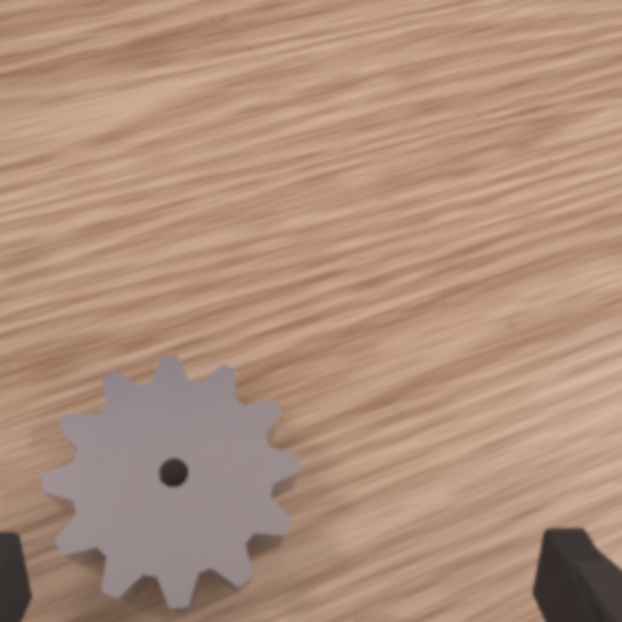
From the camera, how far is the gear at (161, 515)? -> 13.6 centimetres
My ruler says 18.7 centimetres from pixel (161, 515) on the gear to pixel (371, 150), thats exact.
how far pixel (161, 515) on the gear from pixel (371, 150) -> 18.7 centimetres
